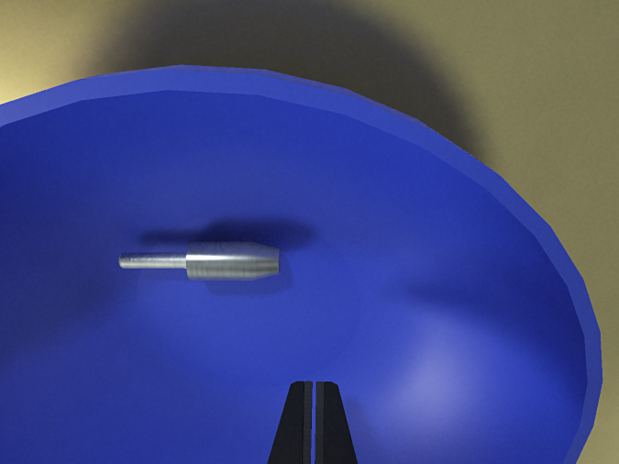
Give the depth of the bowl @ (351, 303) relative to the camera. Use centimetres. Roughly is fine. 16
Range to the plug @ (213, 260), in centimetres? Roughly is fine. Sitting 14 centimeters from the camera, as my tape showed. 14
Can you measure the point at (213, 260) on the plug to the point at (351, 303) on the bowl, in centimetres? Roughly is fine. 4
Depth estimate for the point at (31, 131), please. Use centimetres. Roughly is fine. 10
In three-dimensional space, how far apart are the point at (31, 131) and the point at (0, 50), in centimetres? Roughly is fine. 4
